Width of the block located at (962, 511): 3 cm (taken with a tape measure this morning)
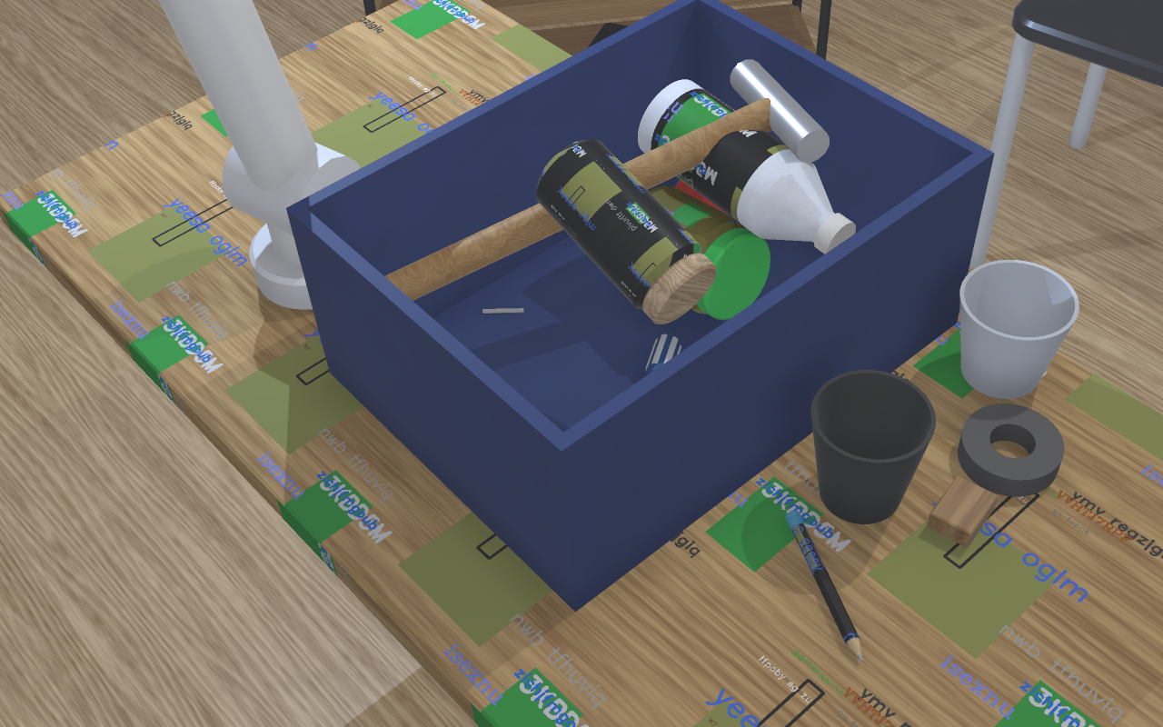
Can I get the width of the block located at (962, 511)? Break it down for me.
Actual span = 3.0 cm (your figure)
No estimate is needed, so the answer is 3.0 cm.
